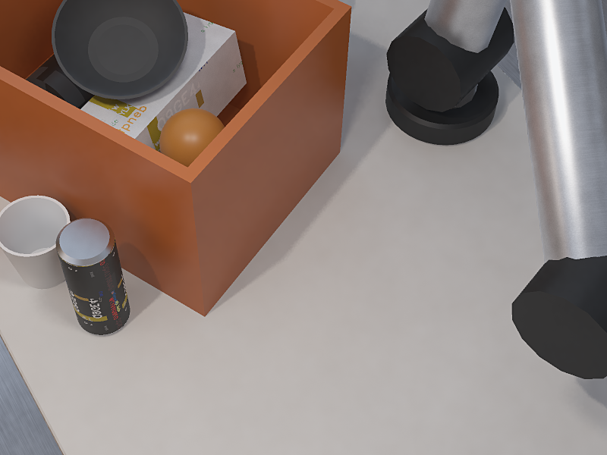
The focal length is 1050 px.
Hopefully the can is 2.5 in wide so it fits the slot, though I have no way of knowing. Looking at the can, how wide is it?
Around 2 in across.
